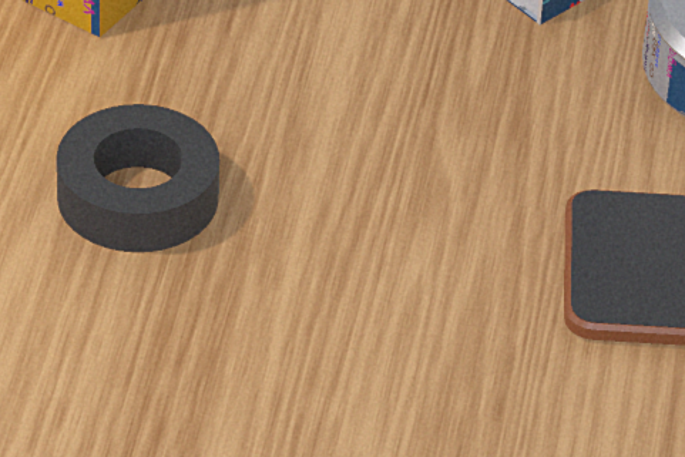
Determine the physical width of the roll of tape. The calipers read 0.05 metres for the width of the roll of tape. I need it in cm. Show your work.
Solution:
Actual span = 5.0 cm (given)
Answer: 5.0 cm
